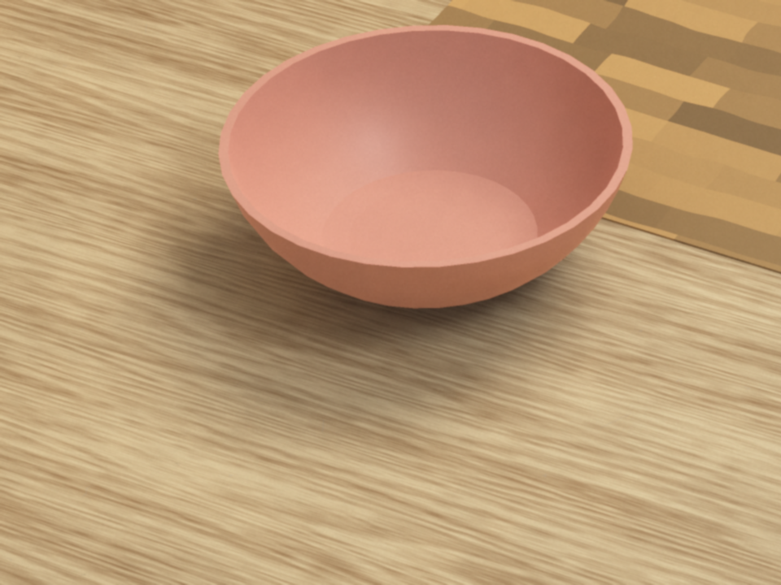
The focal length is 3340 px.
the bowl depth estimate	43in
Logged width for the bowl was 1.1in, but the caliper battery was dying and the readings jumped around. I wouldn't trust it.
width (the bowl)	4.9in
